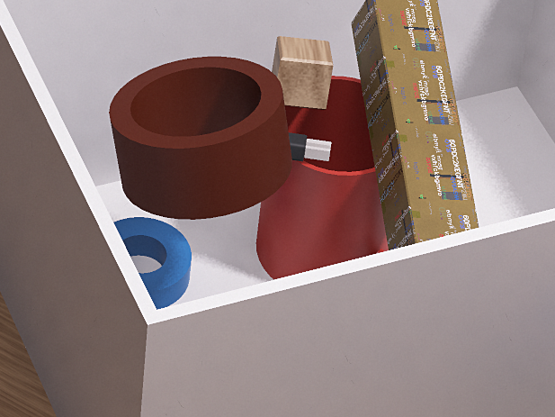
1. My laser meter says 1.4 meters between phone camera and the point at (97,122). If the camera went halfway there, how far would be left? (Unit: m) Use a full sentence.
It works out to 0.7 meters.
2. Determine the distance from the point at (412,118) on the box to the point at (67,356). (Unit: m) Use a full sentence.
As the crow flies, the point at (412,118) on the box to the point at (67,356) is 0.2 meters.
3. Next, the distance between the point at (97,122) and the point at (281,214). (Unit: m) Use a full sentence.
A string stretched from the point at (97,122) to the point at (281,214) would measure 0.1 meters.
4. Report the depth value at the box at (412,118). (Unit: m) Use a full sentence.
Relative to the camera, the box at (412,118) sits at a depth of 1.3 meters.
